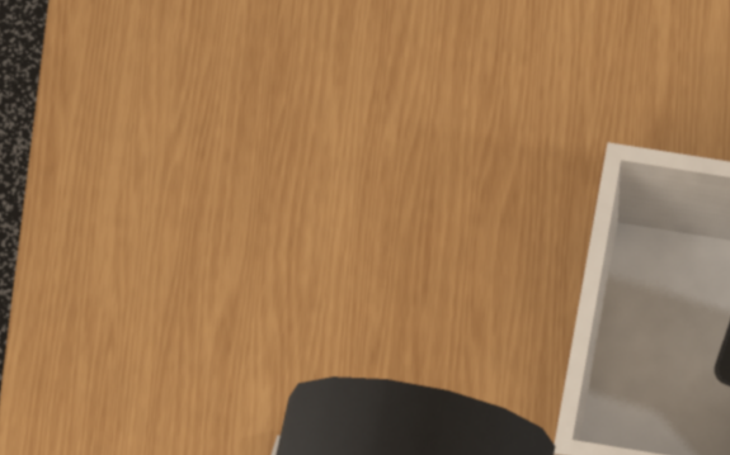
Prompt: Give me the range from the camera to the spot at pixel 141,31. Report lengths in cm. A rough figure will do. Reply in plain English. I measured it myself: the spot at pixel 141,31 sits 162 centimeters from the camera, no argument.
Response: 162 centimeters, as you mentioned.

